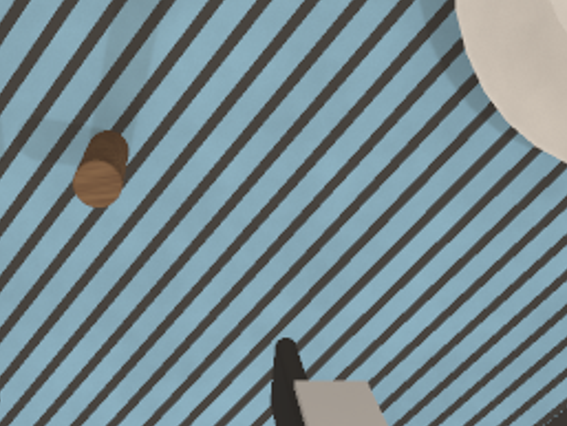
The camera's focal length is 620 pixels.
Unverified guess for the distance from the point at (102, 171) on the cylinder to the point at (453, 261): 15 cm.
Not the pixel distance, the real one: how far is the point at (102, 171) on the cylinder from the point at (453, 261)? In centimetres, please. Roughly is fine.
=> about 20 cm
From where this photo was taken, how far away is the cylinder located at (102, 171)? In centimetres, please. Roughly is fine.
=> about 24 cm
